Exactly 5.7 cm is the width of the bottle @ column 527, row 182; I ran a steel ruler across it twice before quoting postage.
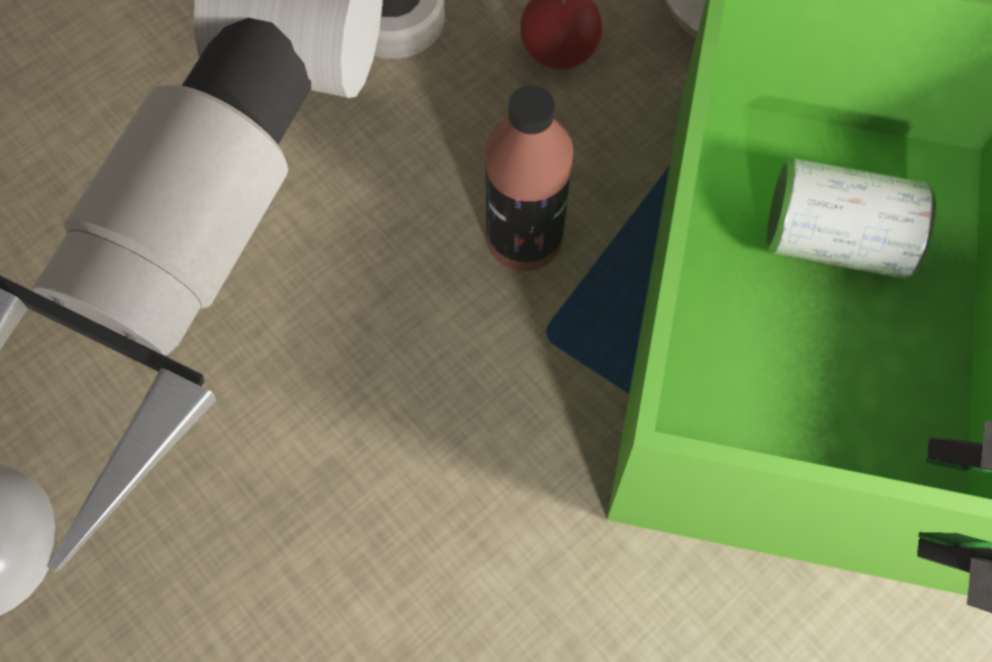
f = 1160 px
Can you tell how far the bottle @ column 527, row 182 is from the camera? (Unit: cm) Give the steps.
Actual size ≈ 5.7 cm (your figure)
Endpoints: (486, 178), (569, 178)
Size in pixels = 569 − 486 = 83 px
Distance from the camera = focal length × actual size / size in pixels = 1160 × 5.7 / 83 = 79.7 cm
